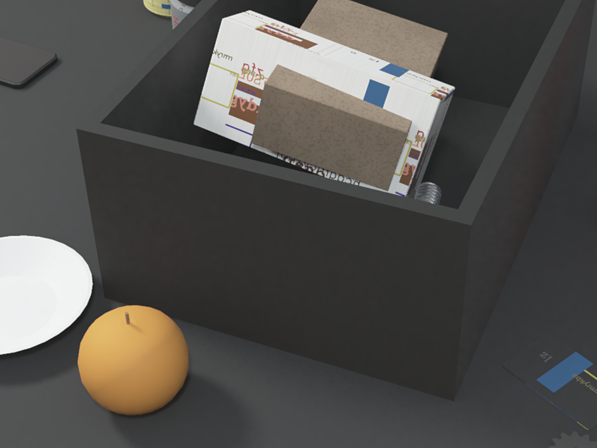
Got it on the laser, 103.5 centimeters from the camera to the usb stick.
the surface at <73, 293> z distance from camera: 96.2 centimeters.
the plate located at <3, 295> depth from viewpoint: 97.5 centimeters.
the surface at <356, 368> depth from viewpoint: 90.4 centimeters.
